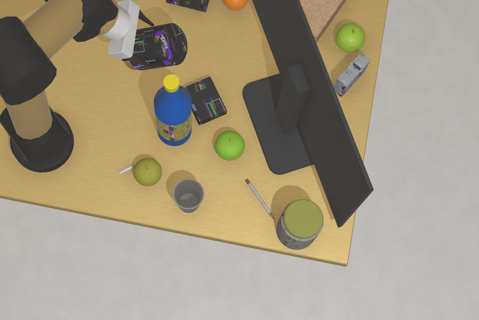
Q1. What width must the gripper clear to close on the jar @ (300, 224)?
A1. 0.3 ft

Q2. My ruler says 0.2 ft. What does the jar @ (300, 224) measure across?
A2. 0.2 ft

